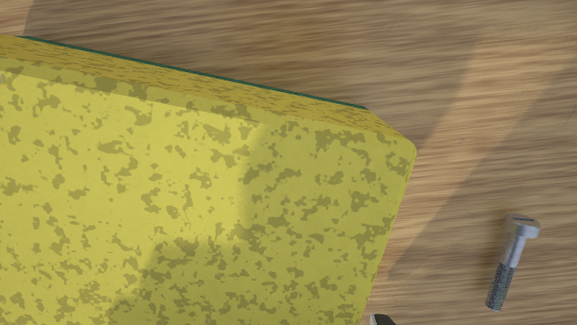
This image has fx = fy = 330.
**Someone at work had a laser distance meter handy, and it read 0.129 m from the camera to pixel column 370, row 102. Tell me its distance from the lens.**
0.129 m.

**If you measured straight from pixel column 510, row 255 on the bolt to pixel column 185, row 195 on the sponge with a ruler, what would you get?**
0.136 m.

